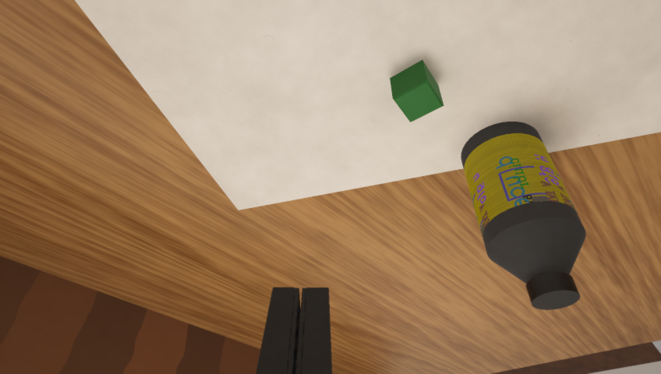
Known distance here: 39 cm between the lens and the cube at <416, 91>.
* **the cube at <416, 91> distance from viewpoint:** 39 cm.
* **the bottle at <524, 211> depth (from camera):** 39 cm.
